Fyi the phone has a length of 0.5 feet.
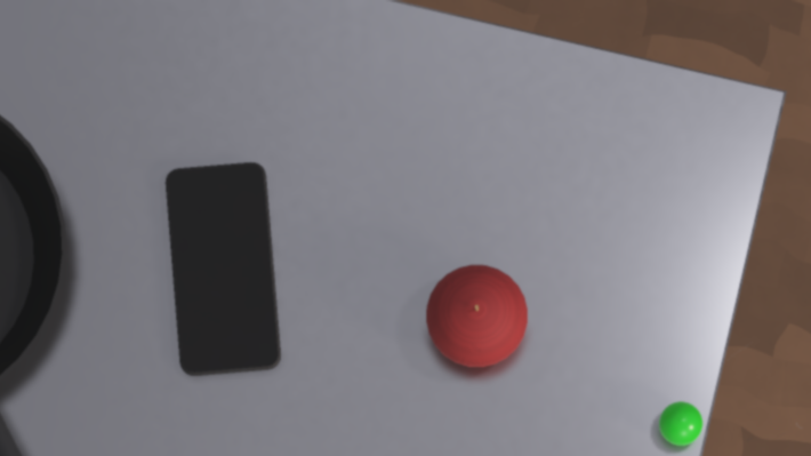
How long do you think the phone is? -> 0.5 feet
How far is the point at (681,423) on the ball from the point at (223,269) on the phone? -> 1.1 feet
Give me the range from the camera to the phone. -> 10.8 feet
